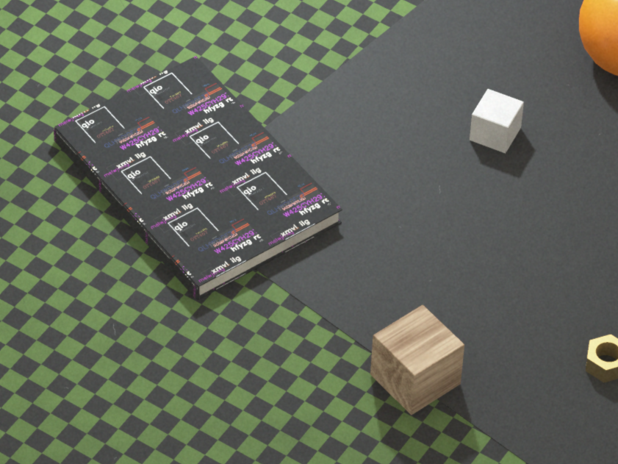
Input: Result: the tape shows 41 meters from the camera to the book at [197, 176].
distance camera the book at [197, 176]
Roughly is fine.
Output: About 2.1 meters, going by the photo. Is 41 meters a typo?
